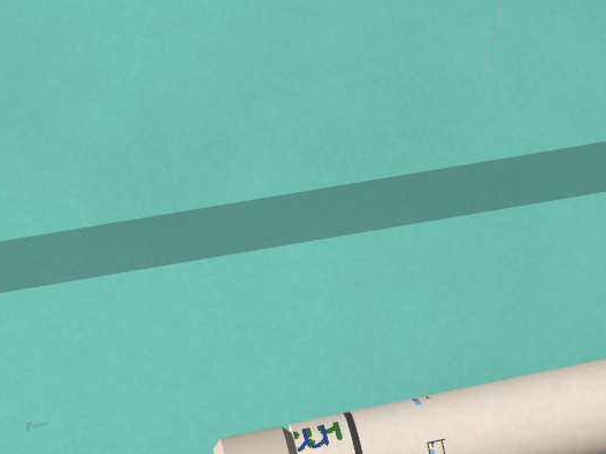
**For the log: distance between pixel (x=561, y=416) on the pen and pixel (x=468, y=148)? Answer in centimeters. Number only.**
4.1

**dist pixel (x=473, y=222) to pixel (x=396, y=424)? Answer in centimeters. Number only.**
3.3

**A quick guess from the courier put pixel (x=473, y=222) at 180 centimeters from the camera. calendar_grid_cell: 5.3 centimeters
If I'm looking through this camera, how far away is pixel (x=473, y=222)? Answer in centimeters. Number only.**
22.8

